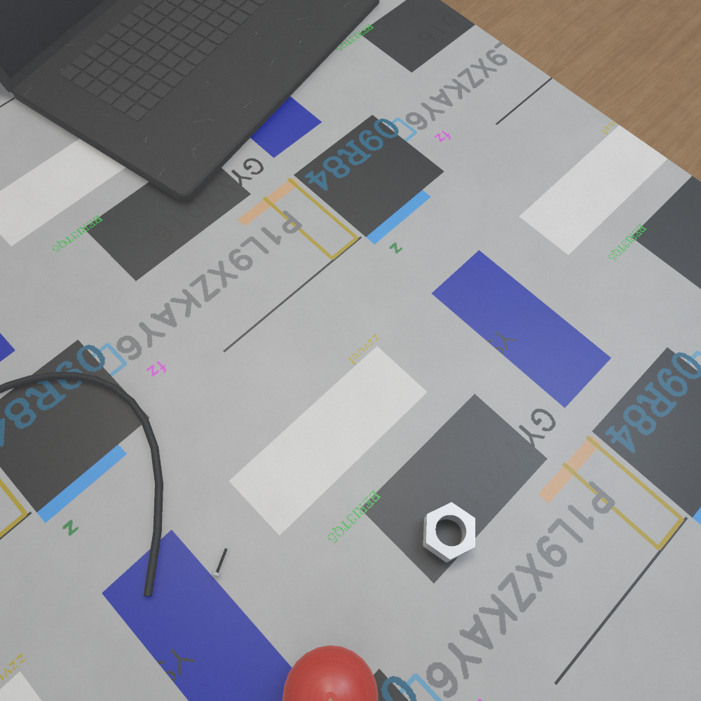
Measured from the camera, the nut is 546mm away.
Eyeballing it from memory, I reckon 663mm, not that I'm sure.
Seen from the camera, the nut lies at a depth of 546mm.
